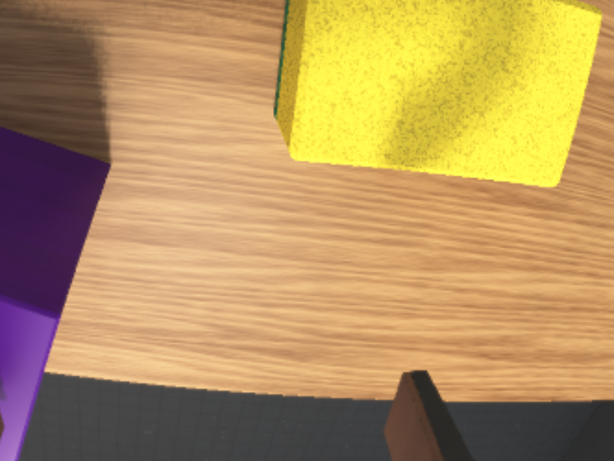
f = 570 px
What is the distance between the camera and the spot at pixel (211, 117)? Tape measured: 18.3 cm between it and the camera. 18.3 cm
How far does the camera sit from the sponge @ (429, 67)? 14.8 cm
